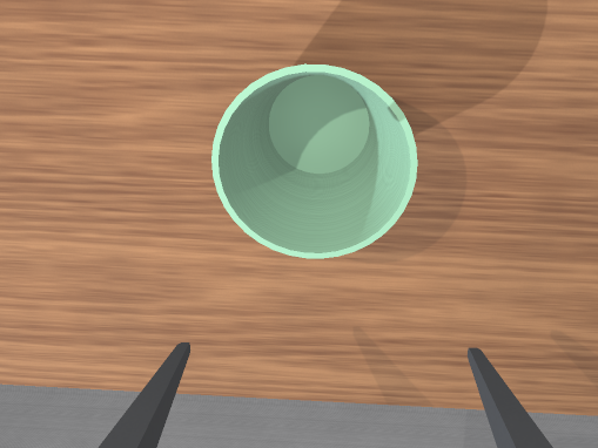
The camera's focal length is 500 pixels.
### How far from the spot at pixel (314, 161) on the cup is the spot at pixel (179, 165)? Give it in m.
0.08 meters.

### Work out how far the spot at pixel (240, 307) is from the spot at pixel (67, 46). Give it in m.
0.19 meters.

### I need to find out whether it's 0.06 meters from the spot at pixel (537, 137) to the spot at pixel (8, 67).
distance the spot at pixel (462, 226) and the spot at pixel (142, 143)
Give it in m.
0.2 meters.

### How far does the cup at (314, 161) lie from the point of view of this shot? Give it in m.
0.29 meters.

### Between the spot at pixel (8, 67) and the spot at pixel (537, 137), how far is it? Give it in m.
0.3 meters.

